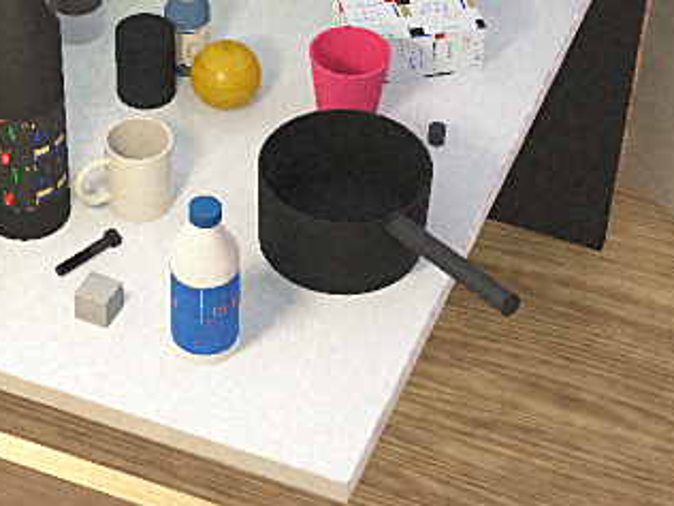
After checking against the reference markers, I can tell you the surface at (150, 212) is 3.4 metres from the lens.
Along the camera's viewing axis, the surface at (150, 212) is 3.4 metres out.
